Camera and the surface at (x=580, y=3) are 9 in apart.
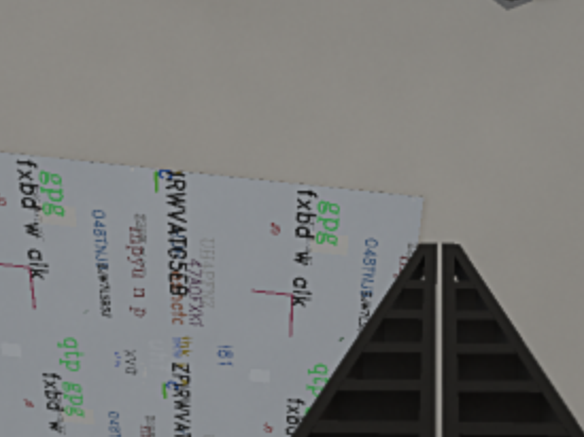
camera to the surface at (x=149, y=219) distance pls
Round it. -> 11 in
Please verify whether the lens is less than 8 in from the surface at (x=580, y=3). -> no
